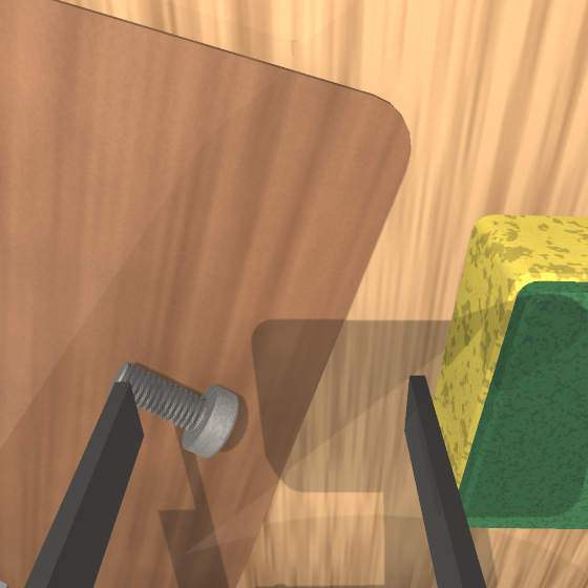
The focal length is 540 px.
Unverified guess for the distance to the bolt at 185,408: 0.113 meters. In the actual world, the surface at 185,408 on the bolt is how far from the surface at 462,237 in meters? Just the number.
0.084
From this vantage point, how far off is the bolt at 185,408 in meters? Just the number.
0.145
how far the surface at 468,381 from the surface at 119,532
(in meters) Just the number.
0.138
